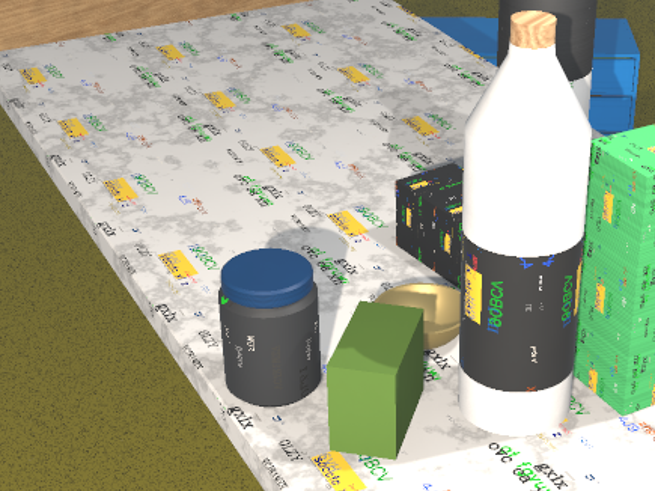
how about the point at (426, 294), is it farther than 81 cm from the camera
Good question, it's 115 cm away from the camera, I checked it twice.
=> yes
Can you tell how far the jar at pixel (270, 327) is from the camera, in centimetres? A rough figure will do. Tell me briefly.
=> 101 cm from the camera.
